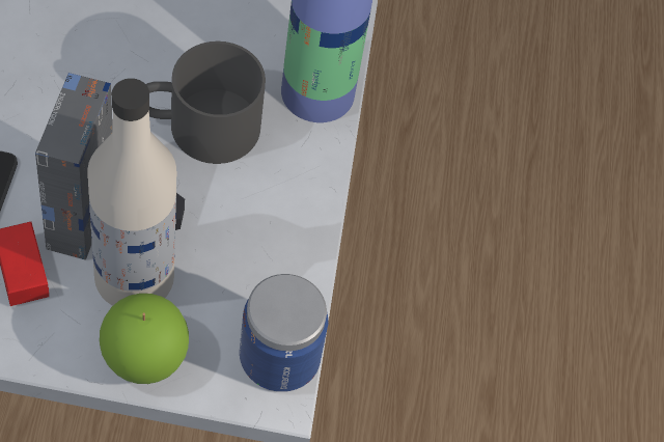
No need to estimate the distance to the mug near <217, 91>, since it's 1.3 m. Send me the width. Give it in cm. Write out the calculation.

Distance = 130.0 cm (as stated)
Opposite edges: (174, 139), (257, 59)
Span in pixels = √((257 − 174)² + (139 − 59)²) = 115 px
Focal length ≈ 1540 px
Actual span = distance × span in pixels / focal length = 130.0 × 115 / 1540 = 9.7 cm
